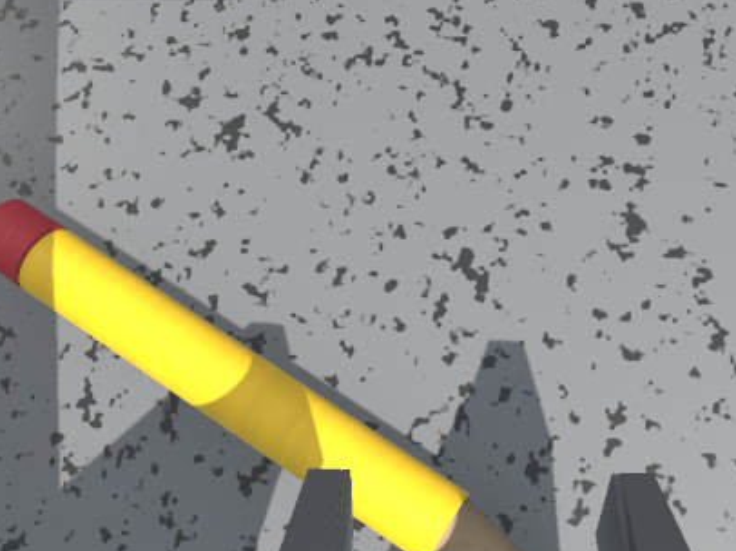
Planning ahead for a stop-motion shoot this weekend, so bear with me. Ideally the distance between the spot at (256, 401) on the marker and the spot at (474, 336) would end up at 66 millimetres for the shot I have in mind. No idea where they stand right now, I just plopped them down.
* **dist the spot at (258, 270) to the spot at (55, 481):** 50 millimetres
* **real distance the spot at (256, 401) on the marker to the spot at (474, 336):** 39 millimetres
